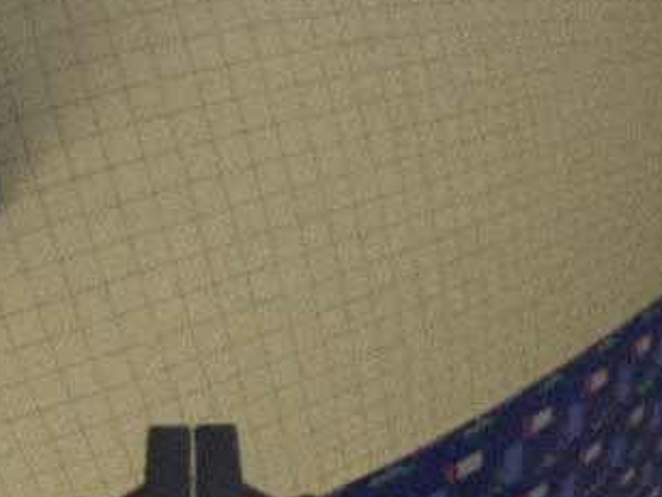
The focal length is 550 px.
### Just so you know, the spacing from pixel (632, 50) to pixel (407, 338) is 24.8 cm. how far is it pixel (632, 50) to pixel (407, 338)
Straight line: 24.8 cm.

